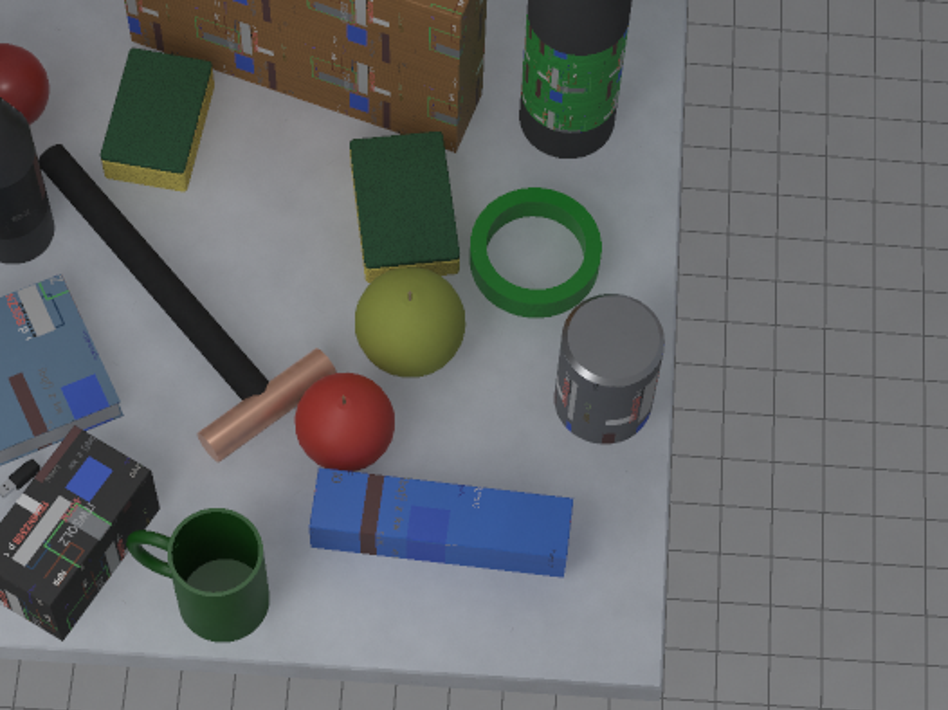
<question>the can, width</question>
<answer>Around 0.07 m across.</answer>
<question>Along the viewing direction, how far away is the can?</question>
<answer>About 1.83 m.</answer>
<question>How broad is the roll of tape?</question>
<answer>I'd put it at 0.1 m.</answer>
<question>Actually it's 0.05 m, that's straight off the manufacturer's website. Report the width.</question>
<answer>0.05 m wide.</answer>
